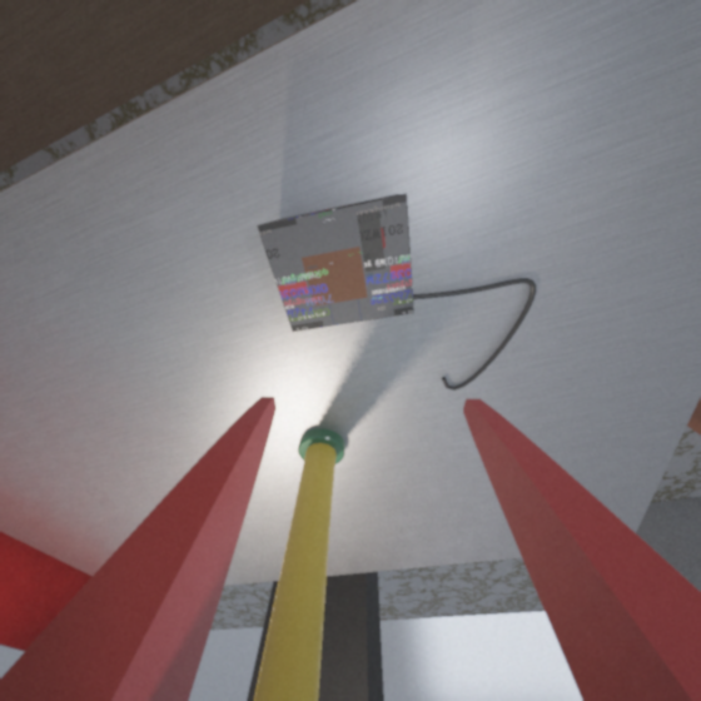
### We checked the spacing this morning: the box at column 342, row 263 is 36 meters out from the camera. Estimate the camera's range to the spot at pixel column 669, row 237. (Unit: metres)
0.292 meters

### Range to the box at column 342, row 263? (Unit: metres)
That 36 meters doesn't fit this picture. I'd estimate 0.244 meters.

